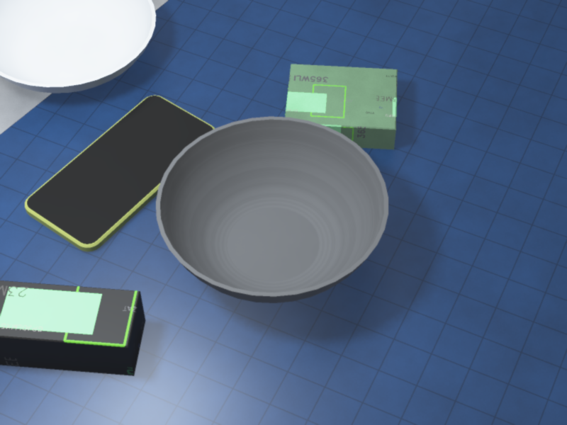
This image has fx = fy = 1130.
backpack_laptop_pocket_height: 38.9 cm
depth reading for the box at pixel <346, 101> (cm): 90.4
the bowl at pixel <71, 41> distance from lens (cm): 98
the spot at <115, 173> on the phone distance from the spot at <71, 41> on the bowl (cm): 16.5
